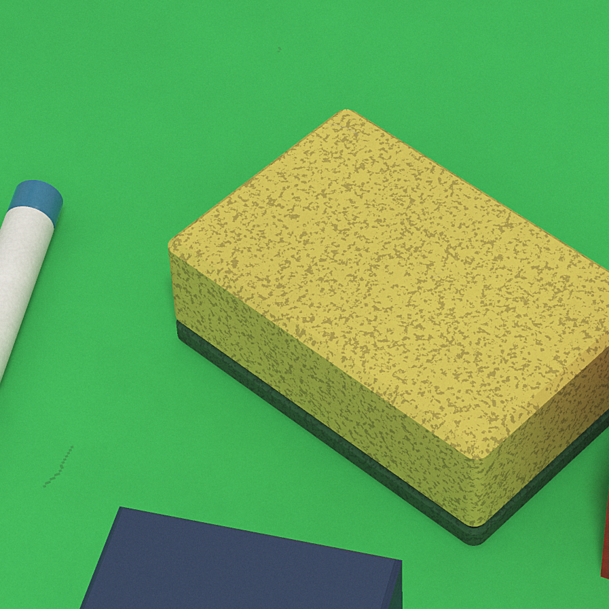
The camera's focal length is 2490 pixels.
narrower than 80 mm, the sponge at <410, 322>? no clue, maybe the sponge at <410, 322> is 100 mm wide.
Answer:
yes
